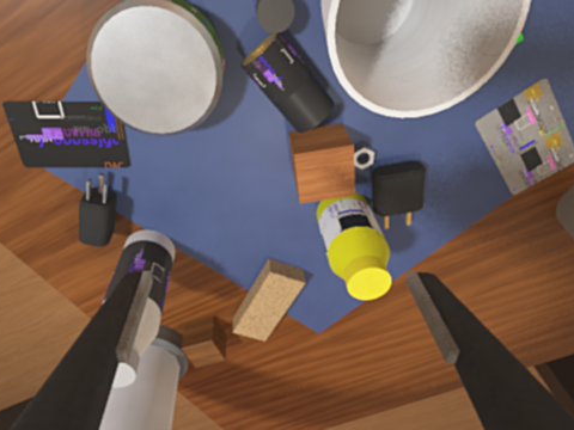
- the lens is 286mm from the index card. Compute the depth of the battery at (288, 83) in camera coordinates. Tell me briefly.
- Roughly 257mm from the viewpoint.
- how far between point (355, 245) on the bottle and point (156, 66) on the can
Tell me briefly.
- Around 179mm.
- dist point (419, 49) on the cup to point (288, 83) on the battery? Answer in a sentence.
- I get 79mm.
